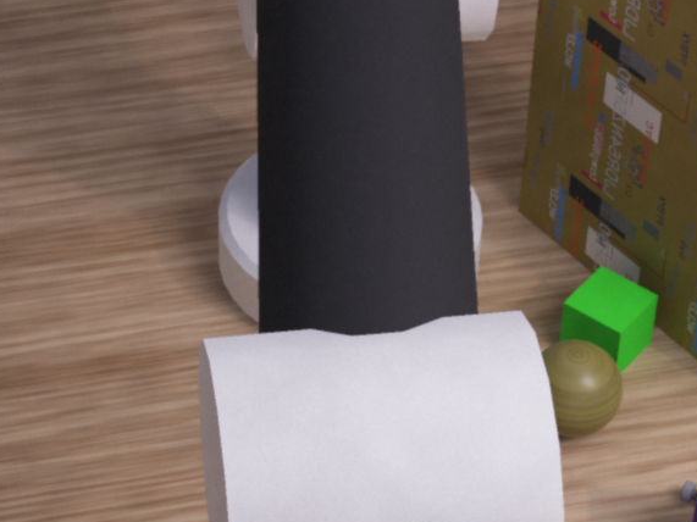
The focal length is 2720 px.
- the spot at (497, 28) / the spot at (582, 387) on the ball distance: 29.3 cm
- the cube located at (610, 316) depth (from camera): 122.5 cm
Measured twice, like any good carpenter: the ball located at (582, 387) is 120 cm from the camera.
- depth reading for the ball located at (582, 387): 120 cm
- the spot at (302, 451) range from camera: 82.5 cm
